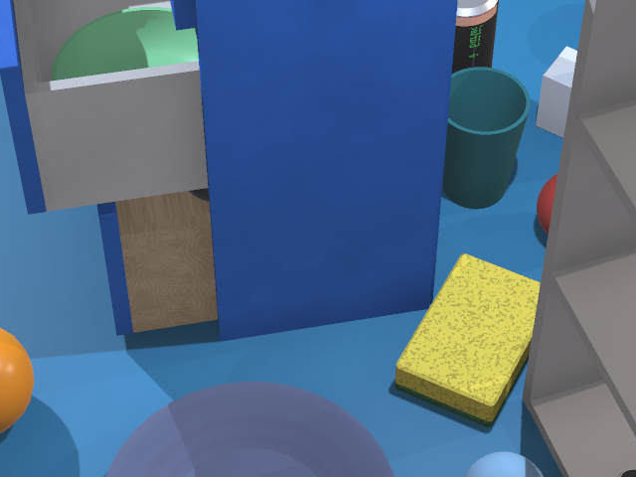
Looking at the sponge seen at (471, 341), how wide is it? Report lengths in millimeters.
77
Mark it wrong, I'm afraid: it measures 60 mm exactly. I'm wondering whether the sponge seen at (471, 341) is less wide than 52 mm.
No
